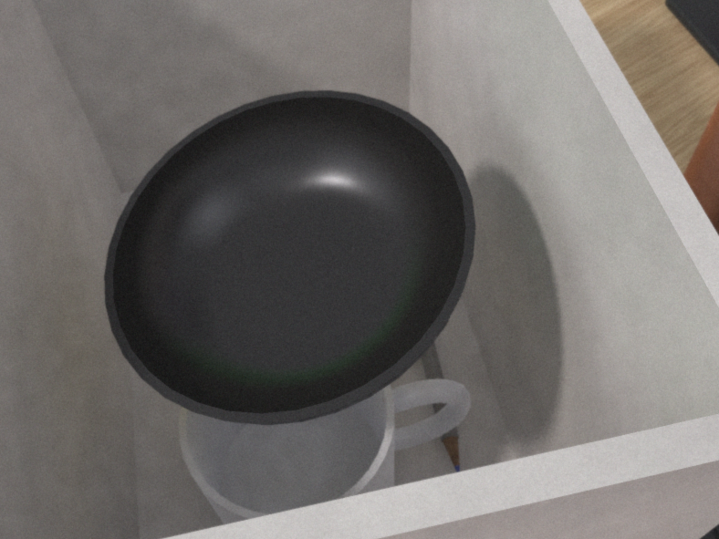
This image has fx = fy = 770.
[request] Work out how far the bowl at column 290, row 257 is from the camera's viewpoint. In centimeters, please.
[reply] 26.7 cm
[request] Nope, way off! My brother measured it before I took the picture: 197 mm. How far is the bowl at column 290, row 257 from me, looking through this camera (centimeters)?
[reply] 19.7 cm
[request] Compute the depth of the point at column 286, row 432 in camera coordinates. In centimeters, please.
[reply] 27.9 cm
